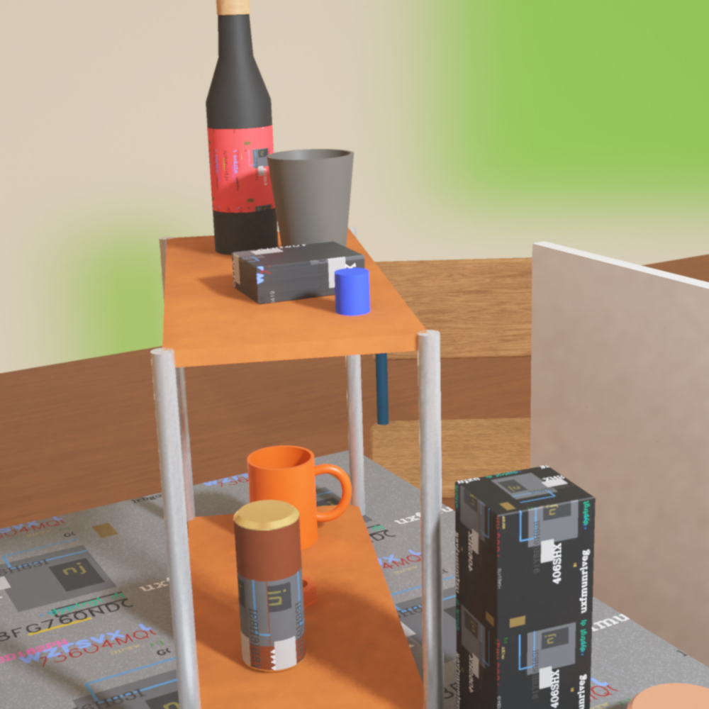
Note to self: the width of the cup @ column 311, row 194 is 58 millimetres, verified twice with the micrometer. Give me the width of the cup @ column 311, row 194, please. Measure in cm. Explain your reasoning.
Actual size ≈ 5.8 cm, as given
So the width is 5.8 cm.
